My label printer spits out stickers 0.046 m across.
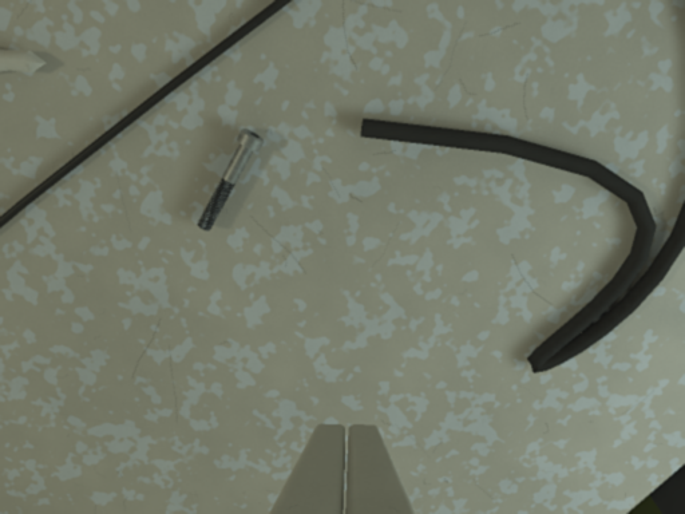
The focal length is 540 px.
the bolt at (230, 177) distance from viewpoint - 0.204 m
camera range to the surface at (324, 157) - 0.208 m
